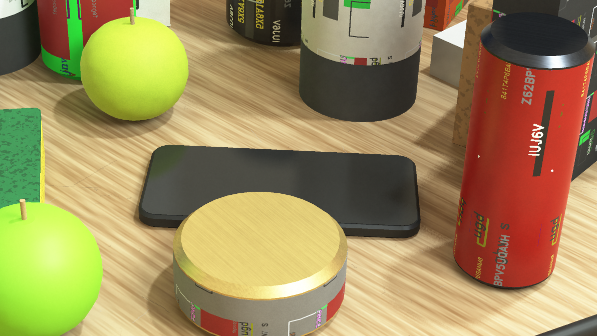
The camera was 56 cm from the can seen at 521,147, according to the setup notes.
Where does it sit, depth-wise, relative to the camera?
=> 56 cm
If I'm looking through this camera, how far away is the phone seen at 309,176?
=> 67.7 cm
